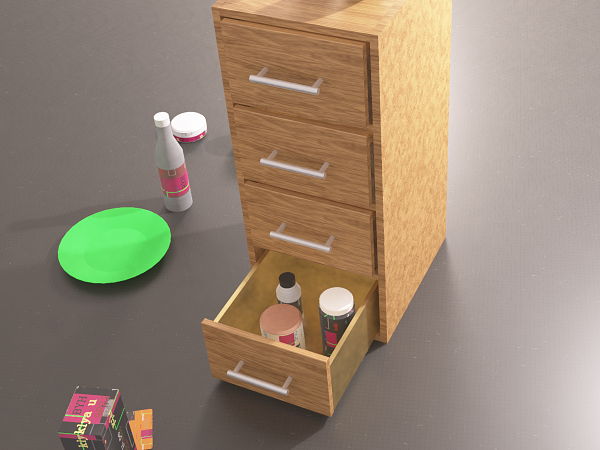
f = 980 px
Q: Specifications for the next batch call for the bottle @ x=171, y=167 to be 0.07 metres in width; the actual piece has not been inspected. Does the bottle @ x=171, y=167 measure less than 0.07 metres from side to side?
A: yes
